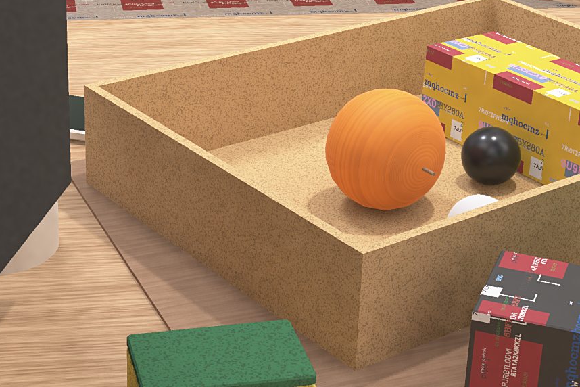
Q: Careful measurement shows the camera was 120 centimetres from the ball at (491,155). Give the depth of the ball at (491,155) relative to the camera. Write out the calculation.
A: Distance ~ 120.0 cm, as given
Answer: 120.0 cm
